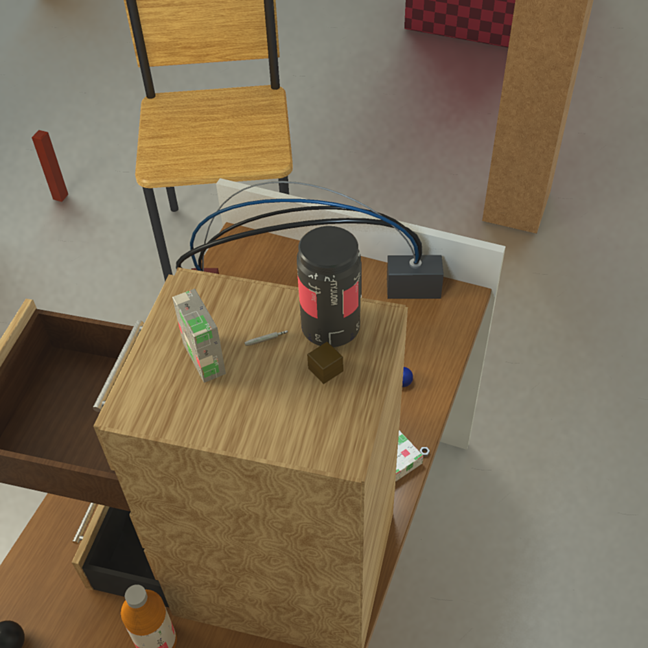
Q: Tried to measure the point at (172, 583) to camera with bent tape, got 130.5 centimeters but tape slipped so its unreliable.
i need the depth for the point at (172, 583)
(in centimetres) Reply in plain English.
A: Somewhere near 131.6 centimeters.
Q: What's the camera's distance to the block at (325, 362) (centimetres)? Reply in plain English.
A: The block at (325, 362) sits about 102.5 centimeters away.
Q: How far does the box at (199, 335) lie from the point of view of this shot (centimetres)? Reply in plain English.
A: Around 98.4 centimeters.
